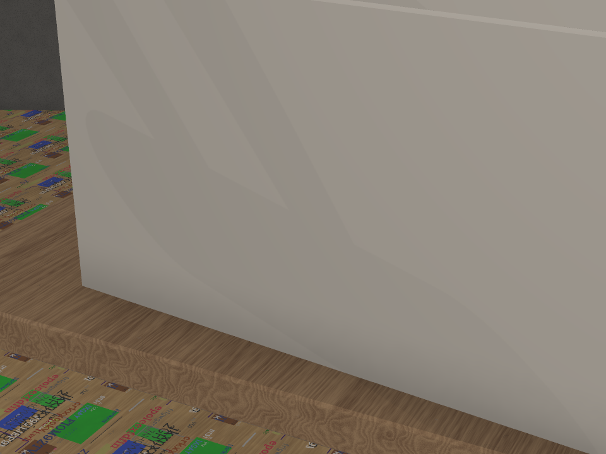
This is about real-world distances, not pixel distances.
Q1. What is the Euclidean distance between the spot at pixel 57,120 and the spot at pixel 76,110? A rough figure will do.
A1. 288 cm

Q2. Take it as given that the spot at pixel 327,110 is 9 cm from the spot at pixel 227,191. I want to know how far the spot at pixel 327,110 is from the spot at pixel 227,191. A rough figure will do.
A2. 9 cm

